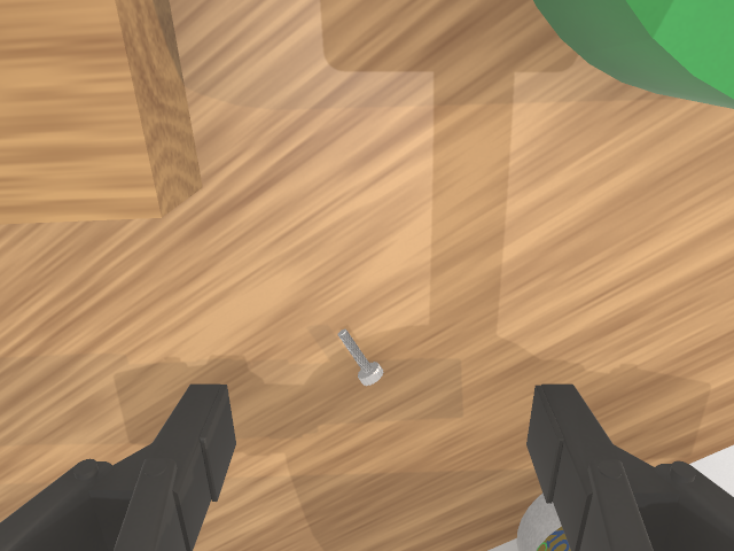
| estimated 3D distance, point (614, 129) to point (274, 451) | 13.6 centimeters |
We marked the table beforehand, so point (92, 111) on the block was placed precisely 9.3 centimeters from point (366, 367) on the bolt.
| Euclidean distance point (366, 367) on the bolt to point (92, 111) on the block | 9.3 centimeters |
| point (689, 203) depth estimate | 13.6 centimeters |
